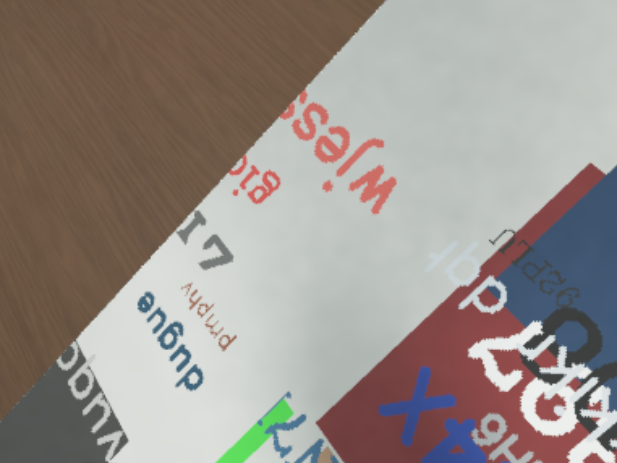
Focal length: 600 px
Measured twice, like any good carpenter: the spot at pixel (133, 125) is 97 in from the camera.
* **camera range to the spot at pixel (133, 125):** 97 in
